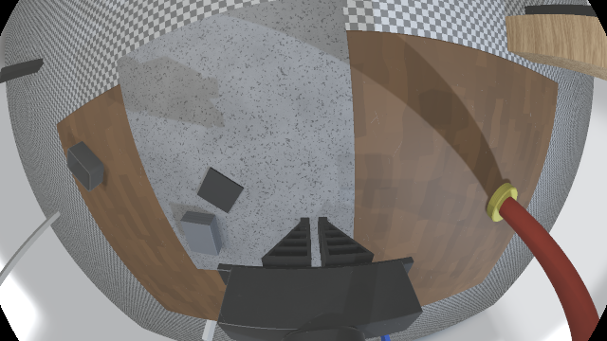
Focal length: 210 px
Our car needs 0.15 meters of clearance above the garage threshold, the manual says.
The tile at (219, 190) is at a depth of 0.28 meters.
